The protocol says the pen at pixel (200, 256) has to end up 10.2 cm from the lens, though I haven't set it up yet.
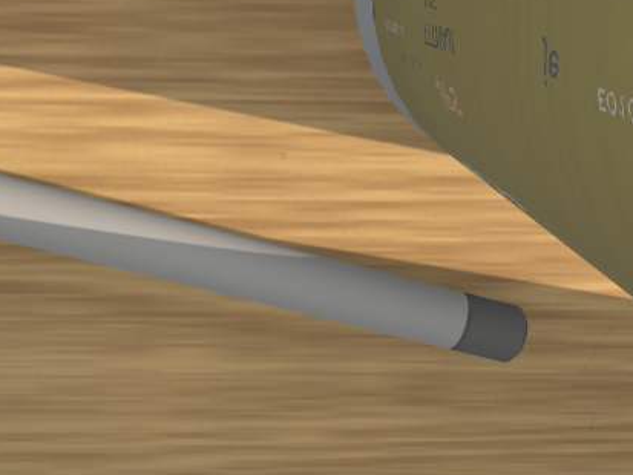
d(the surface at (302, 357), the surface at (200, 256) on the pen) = 3.4 cm.
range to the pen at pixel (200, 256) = 13.6 cm.
